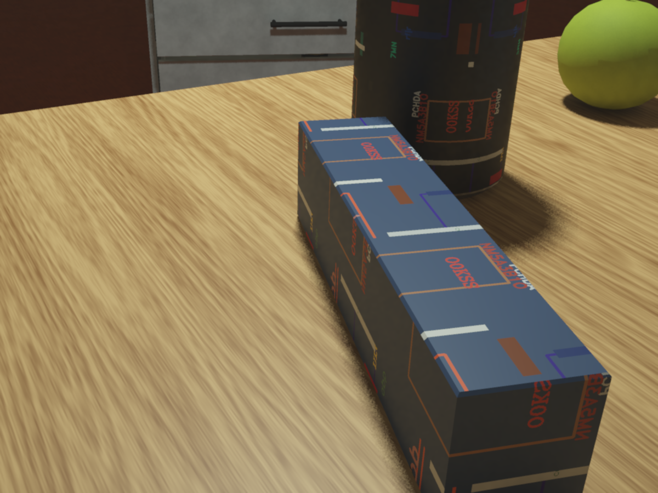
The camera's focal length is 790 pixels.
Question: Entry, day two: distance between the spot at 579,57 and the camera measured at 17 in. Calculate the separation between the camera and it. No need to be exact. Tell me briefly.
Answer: Using the given value, 17 in.

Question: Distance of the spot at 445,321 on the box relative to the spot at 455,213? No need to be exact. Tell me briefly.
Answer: Straight line: 2 in.

